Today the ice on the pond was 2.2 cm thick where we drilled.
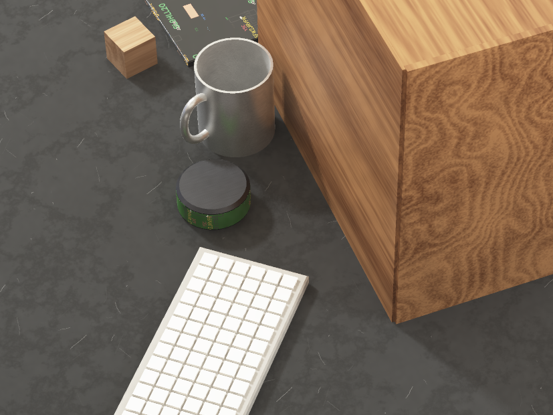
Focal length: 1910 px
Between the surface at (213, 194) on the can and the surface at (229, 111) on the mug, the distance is 10 cm.
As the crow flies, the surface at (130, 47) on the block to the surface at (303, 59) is 28 cm.
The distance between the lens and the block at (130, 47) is 232 cm.
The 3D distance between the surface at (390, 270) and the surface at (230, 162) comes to 27 cm.
